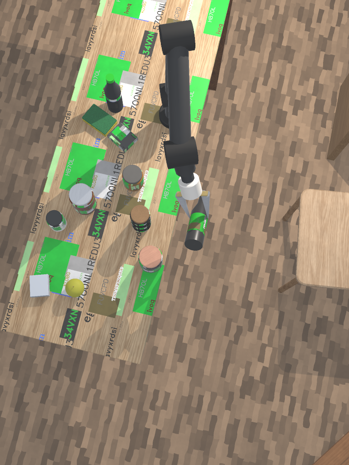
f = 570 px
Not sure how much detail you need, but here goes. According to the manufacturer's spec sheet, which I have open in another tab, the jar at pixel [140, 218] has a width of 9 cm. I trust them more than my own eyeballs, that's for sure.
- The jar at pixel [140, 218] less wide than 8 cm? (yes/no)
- No
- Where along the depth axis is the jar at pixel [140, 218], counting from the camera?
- 265 cm
